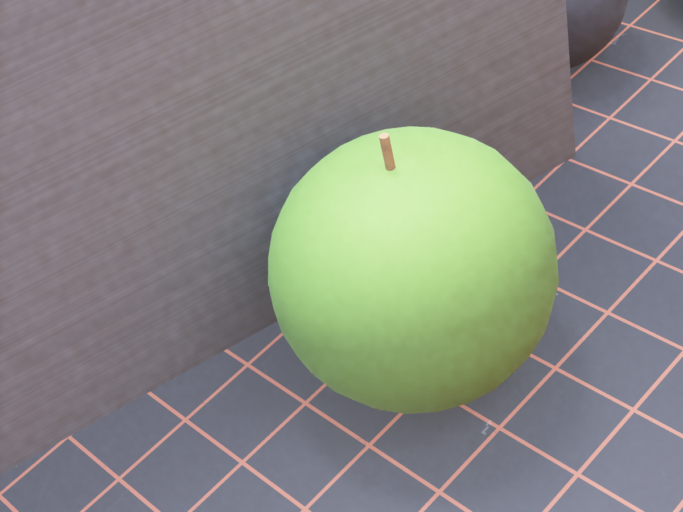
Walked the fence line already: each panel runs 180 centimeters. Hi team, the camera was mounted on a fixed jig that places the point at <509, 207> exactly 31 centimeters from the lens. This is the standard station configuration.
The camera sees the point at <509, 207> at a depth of 31 centimeters.
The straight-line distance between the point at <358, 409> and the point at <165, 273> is 8 centimeters.
